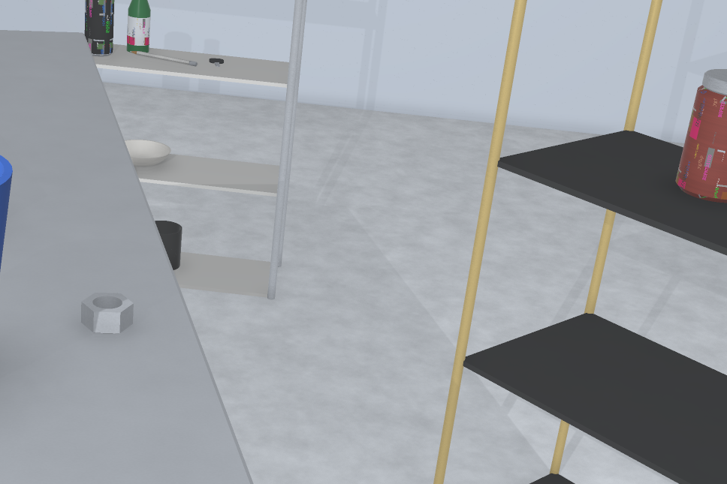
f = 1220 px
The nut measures 22 mm across.
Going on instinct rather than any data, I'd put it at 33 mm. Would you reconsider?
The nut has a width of 22 mm.
